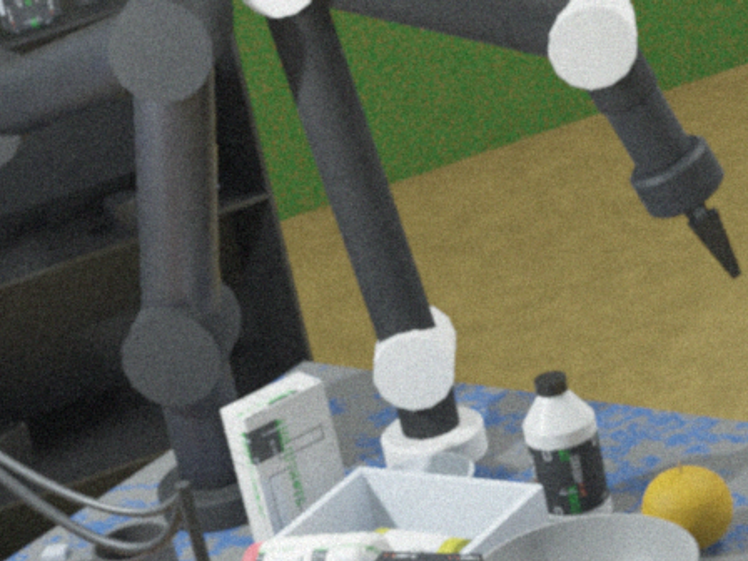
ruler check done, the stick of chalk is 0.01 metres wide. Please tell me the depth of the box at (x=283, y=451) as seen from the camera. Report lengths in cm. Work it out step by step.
Real size ~ 10.0 cm
Opposite edges: (236, 468), (336, 442)
Size in the image = sqrt((336 - 236)**2 + (468 - 442)**2) = 103 px
Focal length ~ 2710 px
Distance = focal length * real size / size in the image = 2710 * 10.0 / 103 = 263.1 cm
